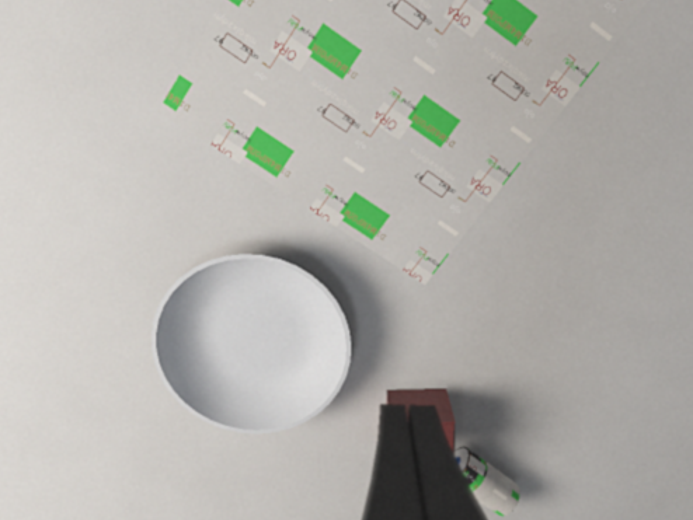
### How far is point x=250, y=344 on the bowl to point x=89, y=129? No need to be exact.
Close to 7 inches.

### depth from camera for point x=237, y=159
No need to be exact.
Around 16 inches.

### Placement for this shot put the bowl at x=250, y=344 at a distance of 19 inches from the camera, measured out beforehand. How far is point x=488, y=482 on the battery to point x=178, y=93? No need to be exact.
It comes to 15 inches.

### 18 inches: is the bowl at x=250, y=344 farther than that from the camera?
yes

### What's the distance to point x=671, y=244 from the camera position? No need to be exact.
The camera is 18 inches from point x=671, y=244.

